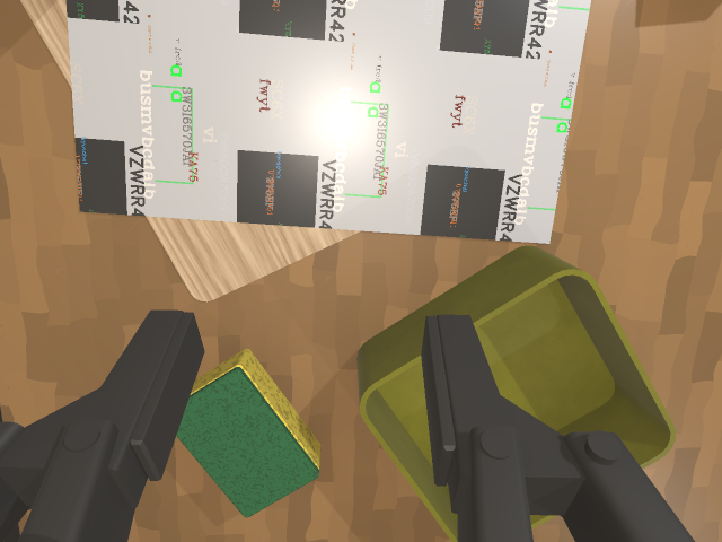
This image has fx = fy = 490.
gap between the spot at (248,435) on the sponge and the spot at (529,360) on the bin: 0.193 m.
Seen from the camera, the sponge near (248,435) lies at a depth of 0.309 m.
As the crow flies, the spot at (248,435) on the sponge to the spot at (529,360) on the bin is 0.193 m.
